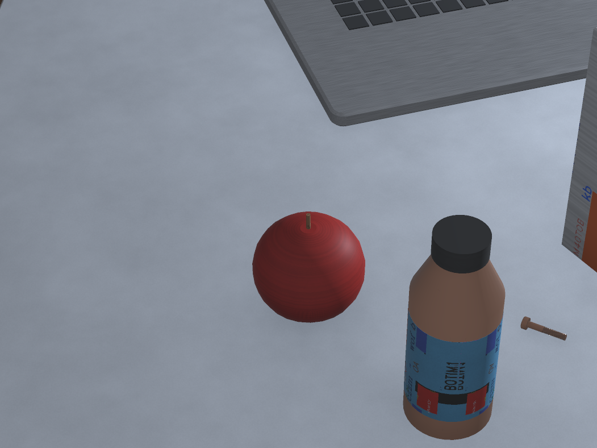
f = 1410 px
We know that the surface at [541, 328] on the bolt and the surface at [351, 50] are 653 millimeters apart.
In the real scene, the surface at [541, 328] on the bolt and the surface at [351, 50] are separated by 653 millimeters, point to point.
